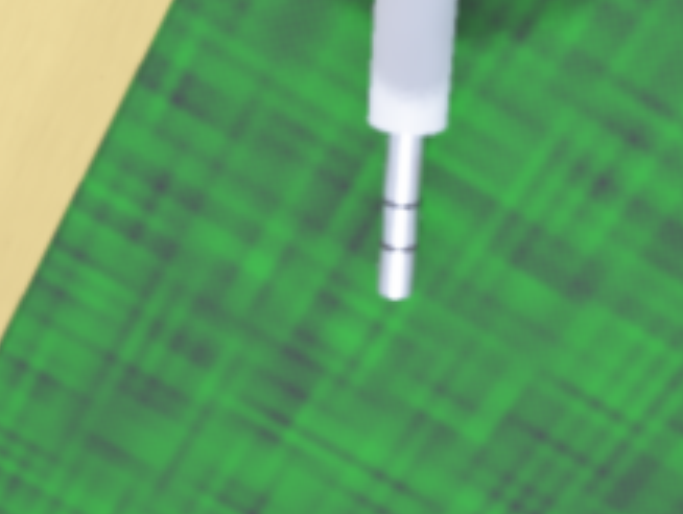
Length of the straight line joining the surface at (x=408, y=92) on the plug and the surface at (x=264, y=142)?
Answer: 3.2 cm
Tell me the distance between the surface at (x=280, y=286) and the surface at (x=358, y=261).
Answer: 1.5 cm
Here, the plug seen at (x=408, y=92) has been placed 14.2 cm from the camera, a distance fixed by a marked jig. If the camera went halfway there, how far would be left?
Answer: 7.1 cm
